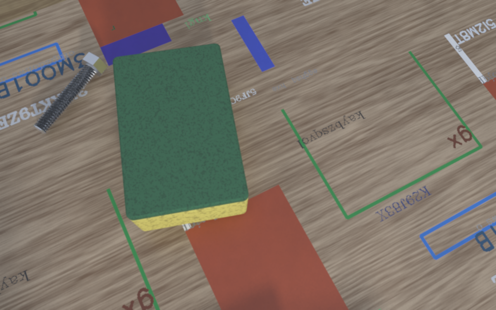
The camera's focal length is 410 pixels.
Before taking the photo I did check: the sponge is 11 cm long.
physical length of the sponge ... 11 cm.
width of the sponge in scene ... 7 cm.
